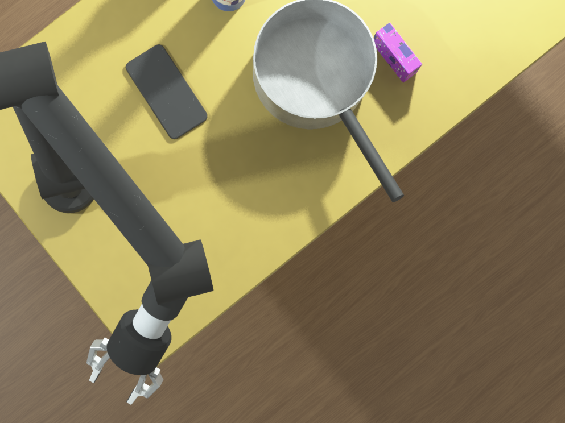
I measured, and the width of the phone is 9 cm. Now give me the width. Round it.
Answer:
9 cm.
